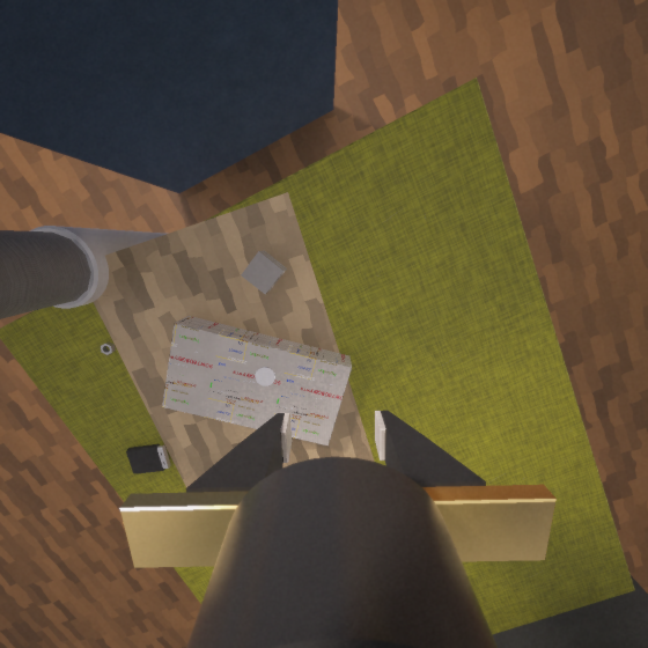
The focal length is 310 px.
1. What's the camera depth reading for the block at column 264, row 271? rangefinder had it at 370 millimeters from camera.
370 millimeters
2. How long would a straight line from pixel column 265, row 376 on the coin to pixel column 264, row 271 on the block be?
130 millimeters
